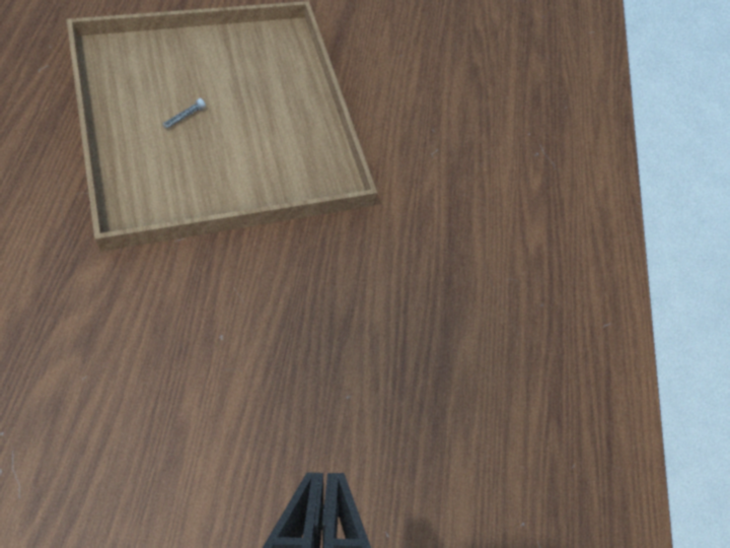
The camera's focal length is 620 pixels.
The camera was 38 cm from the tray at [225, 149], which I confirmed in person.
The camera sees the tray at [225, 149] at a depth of 38 cm.
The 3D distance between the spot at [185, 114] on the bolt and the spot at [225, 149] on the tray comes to 3.4 cm.
